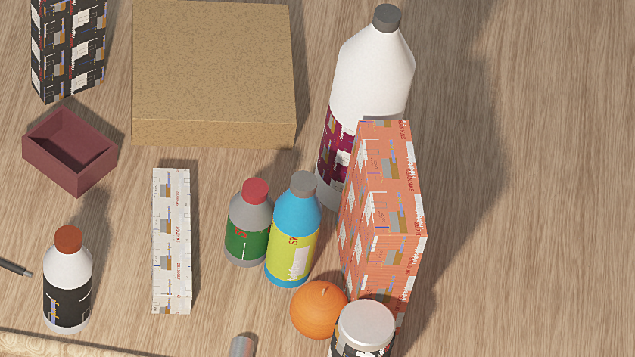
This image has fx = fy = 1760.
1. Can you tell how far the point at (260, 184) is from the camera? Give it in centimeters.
201
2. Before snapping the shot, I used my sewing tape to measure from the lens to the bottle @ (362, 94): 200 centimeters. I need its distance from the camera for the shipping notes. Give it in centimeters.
200
